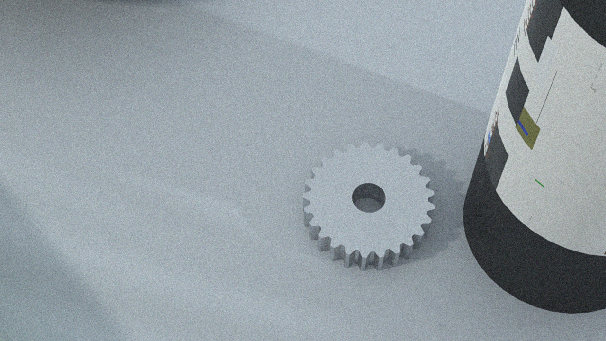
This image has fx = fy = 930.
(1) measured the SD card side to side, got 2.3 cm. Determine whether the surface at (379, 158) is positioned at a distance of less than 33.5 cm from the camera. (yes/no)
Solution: Yes
